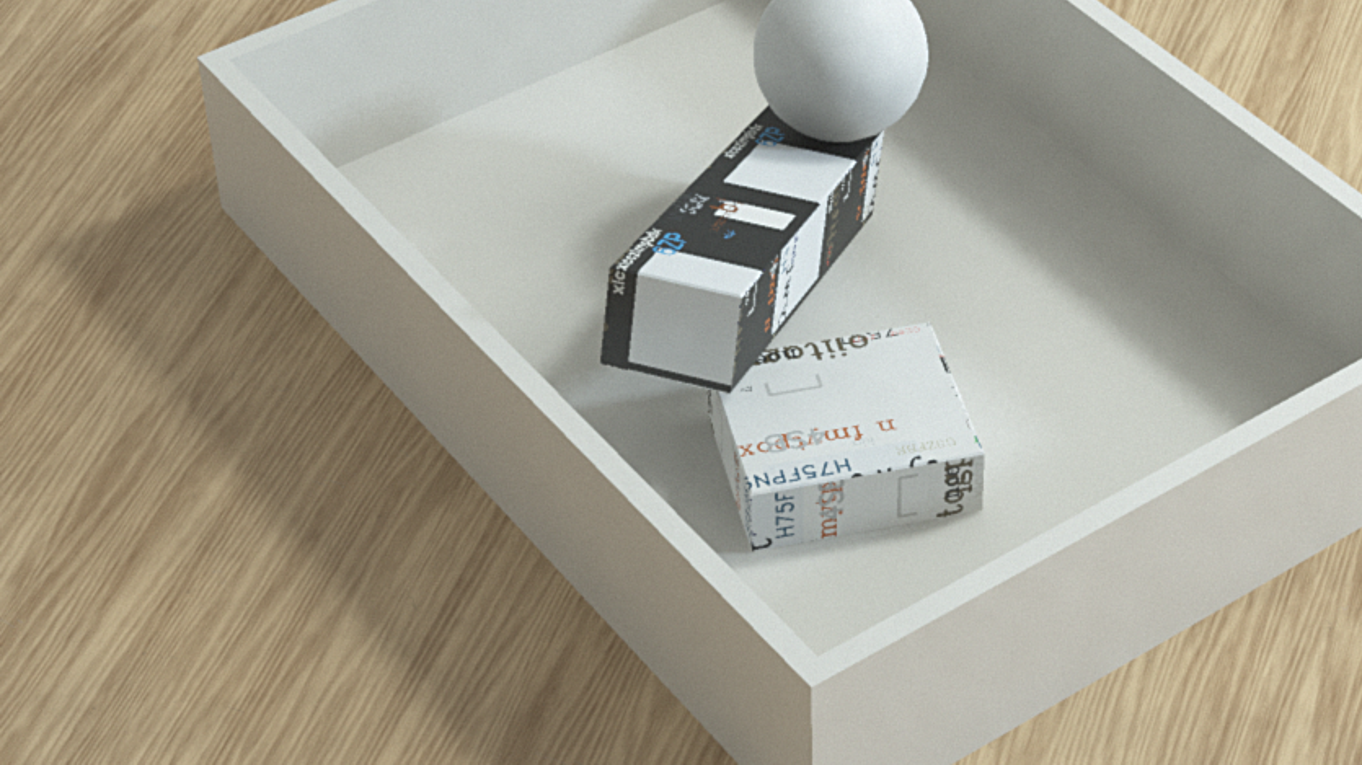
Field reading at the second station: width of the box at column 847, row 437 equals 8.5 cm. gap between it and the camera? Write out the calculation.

Physical size ≈ 8.5 cm, as given
Endpoints: (721, 457), (966, 413)
Size in the image = √((966 - 721)² + (457 - 413)²) = 249 px
Focal length ≈ 3240 px
Distance from the camera = focal length × physical size / size in the image = 3240 × 8.5 / 249 = 110.6 cm
